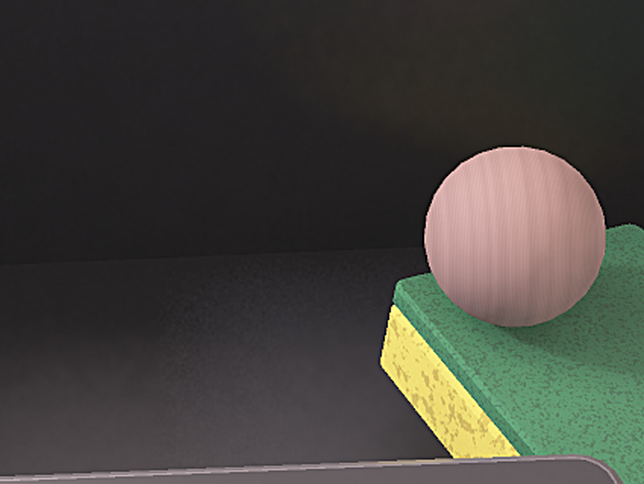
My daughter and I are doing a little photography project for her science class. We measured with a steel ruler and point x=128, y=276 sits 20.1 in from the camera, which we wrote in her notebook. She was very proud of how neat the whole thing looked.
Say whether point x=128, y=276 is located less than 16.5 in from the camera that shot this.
Nope
